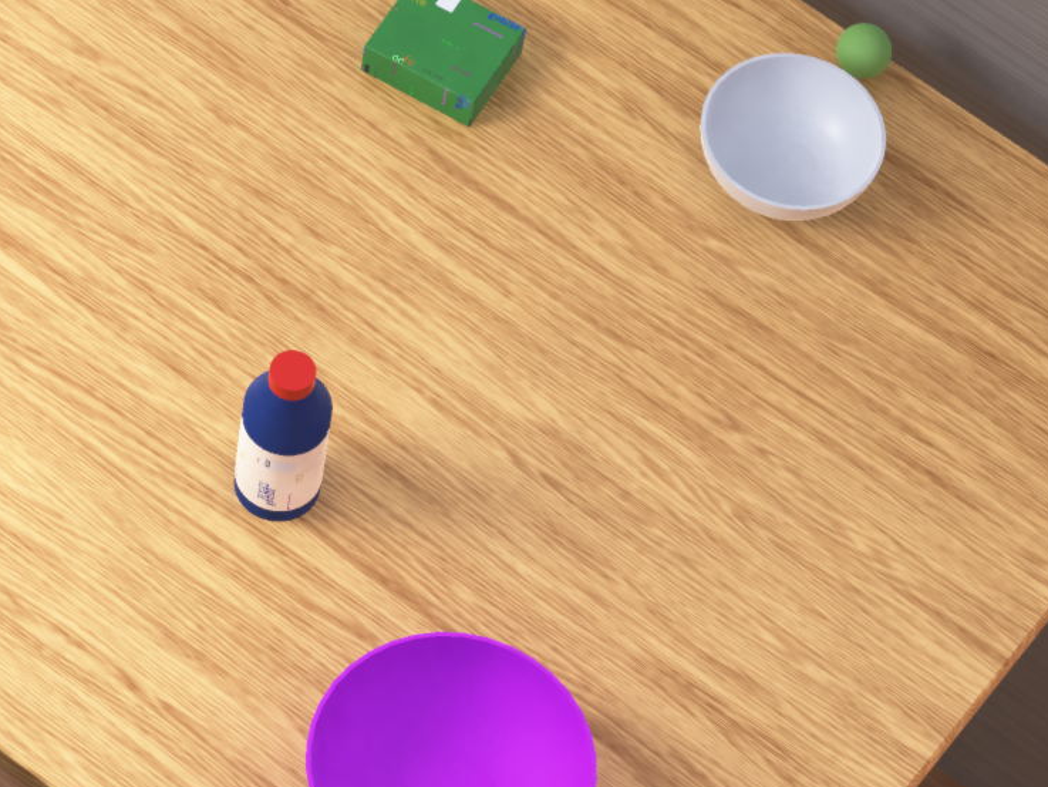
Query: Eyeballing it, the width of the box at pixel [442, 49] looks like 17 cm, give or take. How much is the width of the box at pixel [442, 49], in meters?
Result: 0.09 m
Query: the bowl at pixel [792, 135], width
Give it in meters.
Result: 0.13 m
